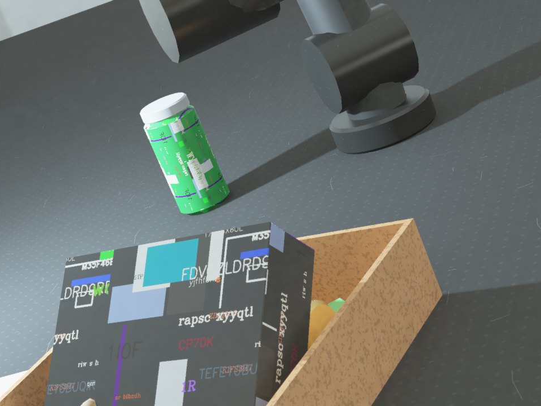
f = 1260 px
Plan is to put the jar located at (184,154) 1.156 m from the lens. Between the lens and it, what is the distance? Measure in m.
1.528 m
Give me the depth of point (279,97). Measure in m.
1.952 m
